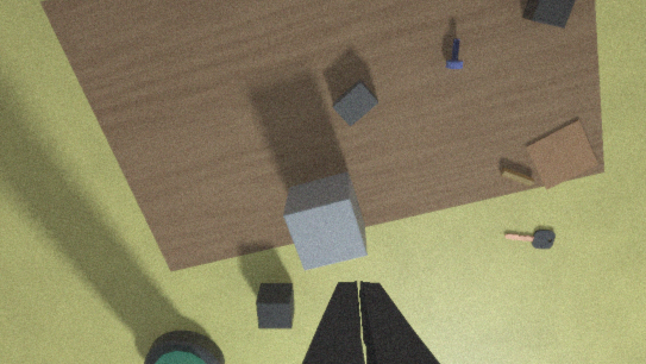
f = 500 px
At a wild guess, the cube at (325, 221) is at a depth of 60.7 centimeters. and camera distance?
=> 43.9 centimeters
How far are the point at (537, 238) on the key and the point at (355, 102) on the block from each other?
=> 23.7 centimeters
